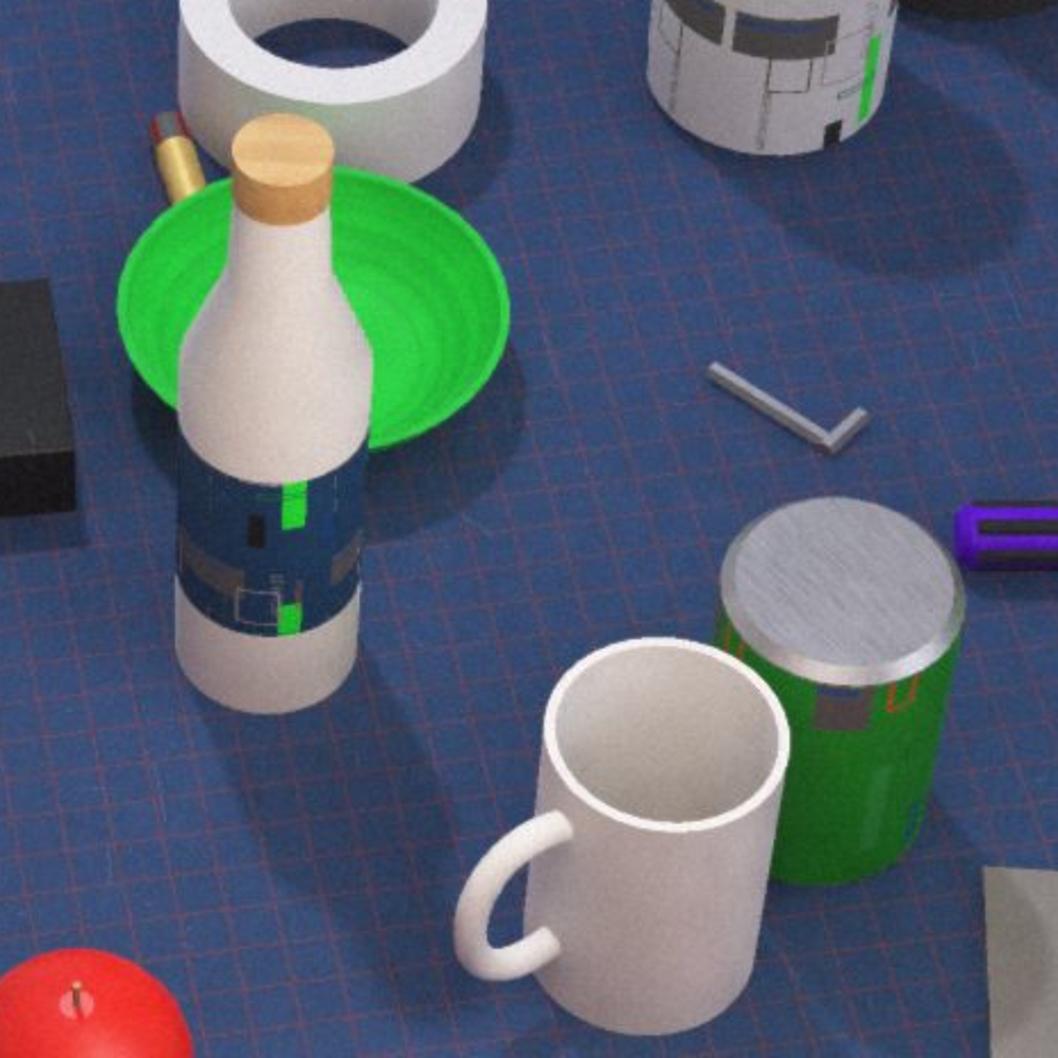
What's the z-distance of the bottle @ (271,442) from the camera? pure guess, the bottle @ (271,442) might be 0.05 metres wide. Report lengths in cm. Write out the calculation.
Actual size ≈ 5.9 cm
Edges: (177, 412), (368, 415)
Size in pixels = √((368 - 177)² + (415 - 412)²) = 191 px
Focal length ≈ 4800 px
Depth = focal length · actual size / size in pixels = 4800 · 5.9 / 191 = 148.3 cm
